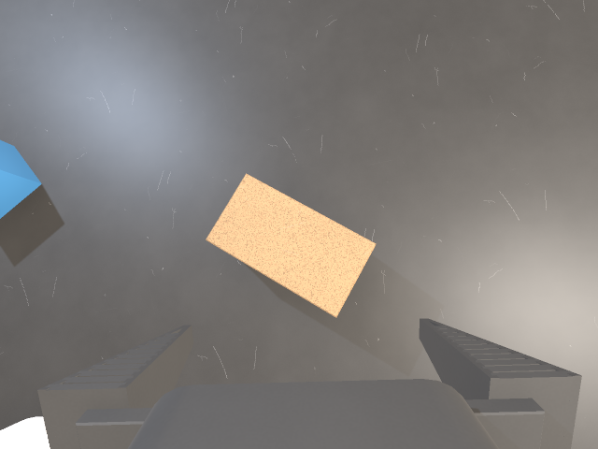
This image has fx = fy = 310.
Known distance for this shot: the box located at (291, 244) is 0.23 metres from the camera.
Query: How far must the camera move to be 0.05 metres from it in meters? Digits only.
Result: 0.18
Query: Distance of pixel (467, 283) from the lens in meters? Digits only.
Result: 0.267
